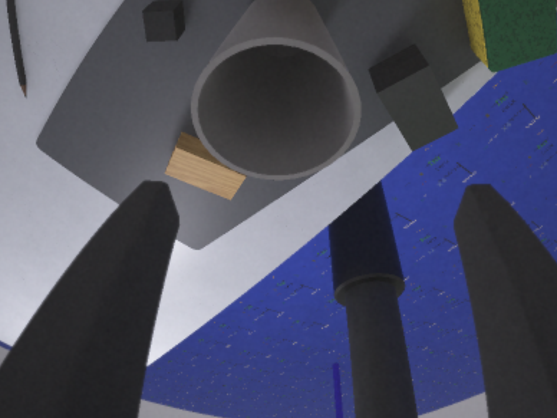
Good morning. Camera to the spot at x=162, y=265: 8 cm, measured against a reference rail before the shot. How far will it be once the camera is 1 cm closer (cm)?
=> That would be 7 cm.
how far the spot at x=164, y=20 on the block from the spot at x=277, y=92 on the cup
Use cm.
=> Straight line: 7 cm.
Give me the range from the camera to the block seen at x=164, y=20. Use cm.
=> 18 cm from the camera.
